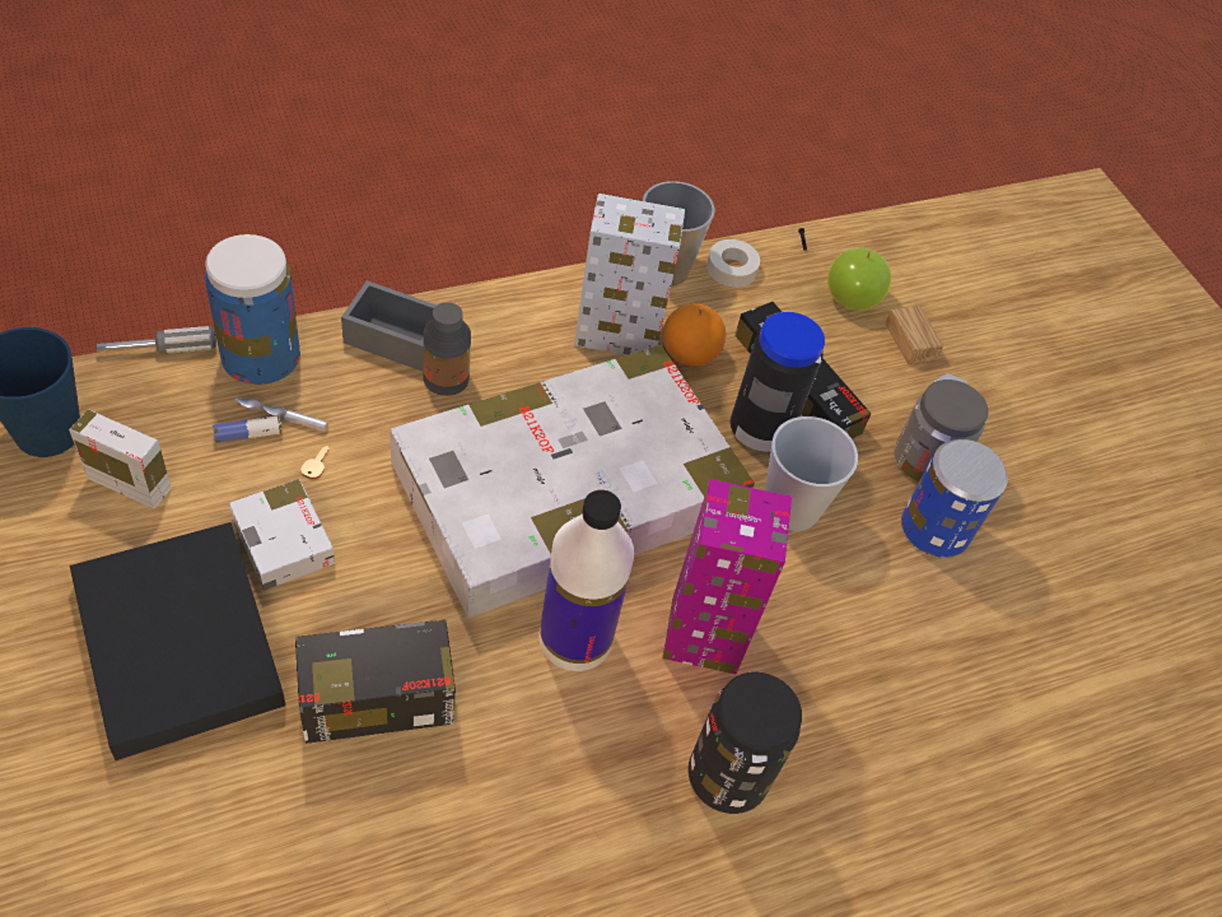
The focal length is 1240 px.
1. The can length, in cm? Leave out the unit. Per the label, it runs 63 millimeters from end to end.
6.3
